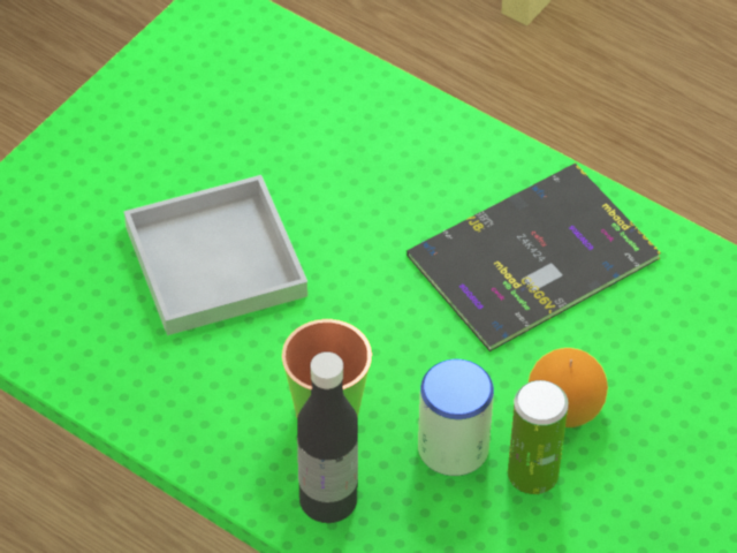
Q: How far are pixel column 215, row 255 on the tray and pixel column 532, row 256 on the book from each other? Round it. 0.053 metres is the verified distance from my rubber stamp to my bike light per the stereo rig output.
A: 0.3 metres
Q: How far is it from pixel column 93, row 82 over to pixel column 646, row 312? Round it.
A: 0.7 metres
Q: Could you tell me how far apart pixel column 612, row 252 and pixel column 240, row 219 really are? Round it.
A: 0.4 metres
